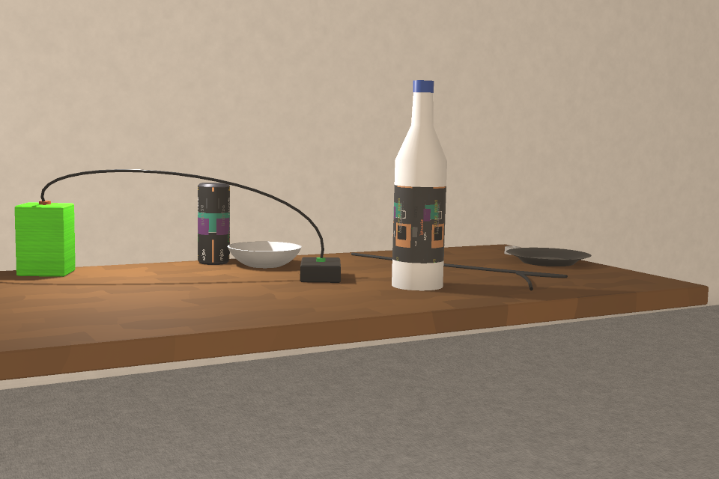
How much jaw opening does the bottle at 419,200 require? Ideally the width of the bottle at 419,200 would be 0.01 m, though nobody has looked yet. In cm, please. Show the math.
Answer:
Depth ≈ 128.0 cm
Endpoints: (395, 184), (446, 186)
Span in pixels = √((446 - 395)² + (186 - 184)²) = 51 px
Focal length ≈ 890 px
True span = depth × span in pixels / focal length = 128.0 × 51 / 890 = 7.3 cm
